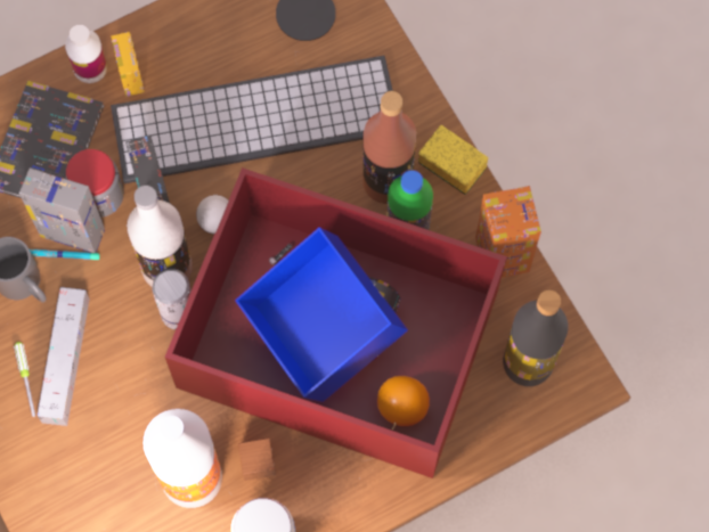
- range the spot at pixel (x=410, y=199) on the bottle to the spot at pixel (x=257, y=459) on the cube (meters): 0.4
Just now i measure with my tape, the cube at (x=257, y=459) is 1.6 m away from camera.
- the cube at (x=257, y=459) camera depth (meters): 1.6
